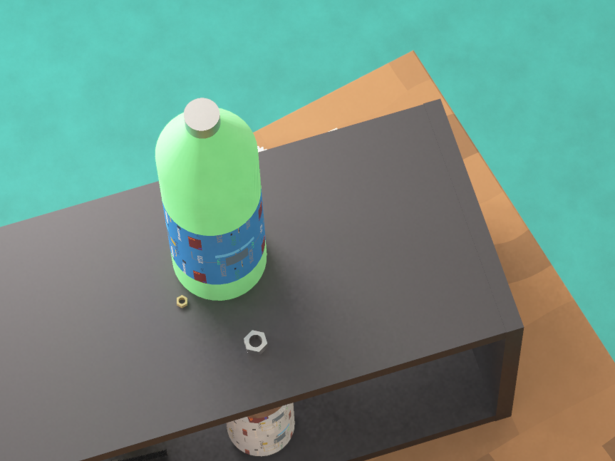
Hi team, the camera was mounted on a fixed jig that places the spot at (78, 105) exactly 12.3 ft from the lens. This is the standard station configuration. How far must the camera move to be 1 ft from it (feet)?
11.3 ft

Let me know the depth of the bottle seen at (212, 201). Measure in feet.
7.9 ft

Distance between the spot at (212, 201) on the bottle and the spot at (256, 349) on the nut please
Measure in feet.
0.7 ft

